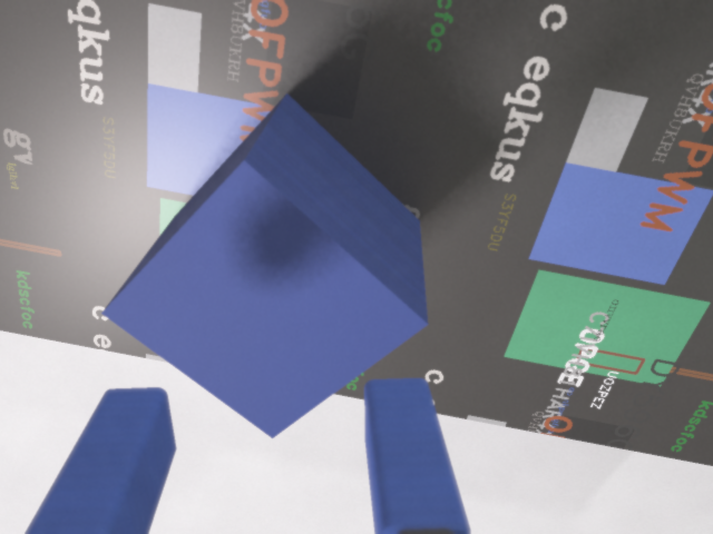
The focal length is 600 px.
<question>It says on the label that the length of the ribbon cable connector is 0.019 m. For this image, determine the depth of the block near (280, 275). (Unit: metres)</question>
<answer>0.112 m</answer>
